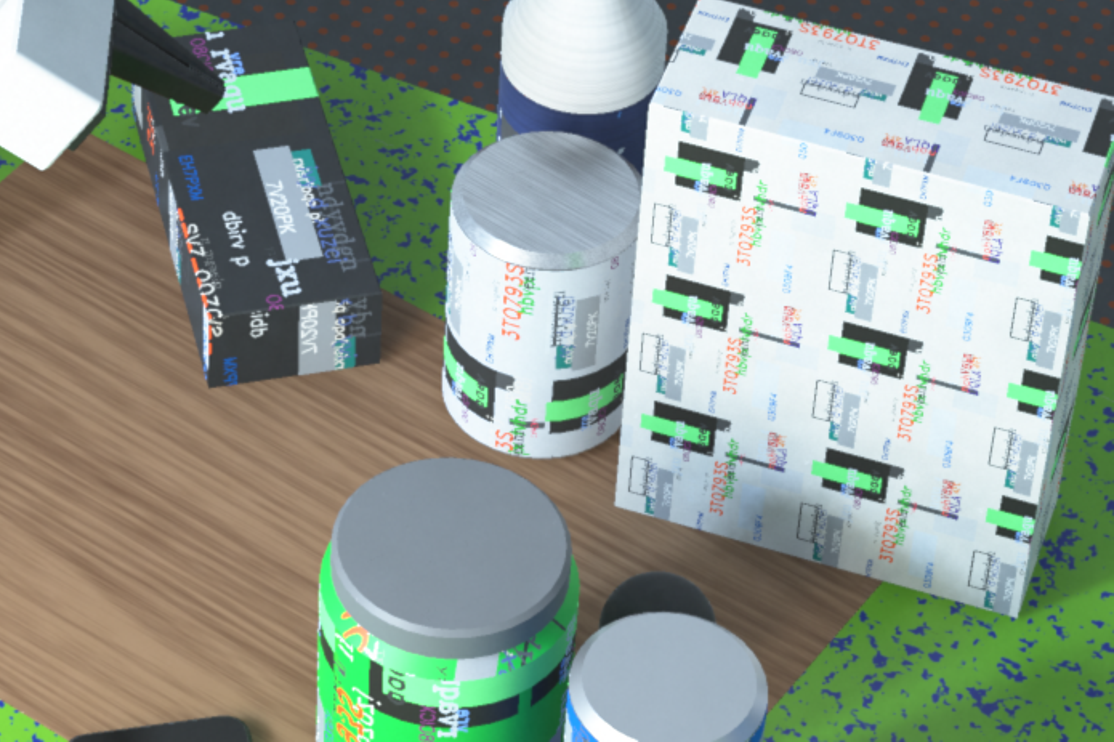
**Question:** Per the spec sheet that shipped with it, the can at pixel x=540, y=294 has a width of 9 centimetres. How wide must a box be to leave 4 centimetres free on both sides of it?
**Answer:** 17 centimetres.

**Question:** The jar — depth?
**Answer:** ~201 centimetres.

